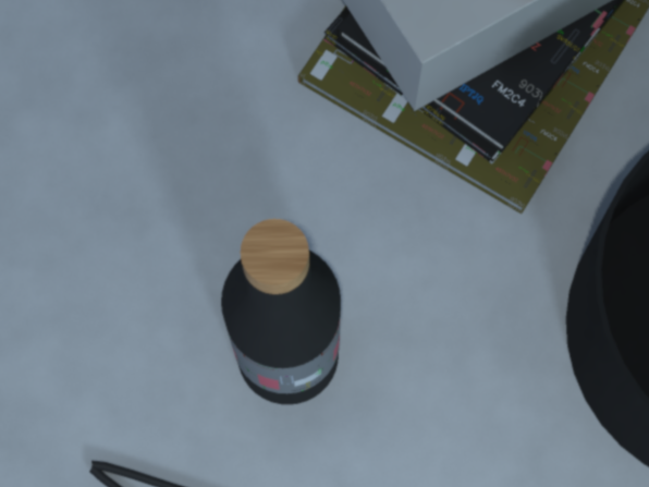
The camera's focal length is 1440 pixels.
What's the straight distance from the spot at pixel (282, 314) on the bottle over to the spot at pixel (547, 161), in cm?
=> roughly 26.2 centimeters
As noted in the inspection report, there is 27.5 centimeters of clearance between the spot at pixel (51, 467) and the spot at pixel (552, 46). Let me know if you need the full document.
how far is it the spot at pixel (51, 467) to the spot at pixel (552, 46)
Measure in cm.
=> 27.5 centimeters
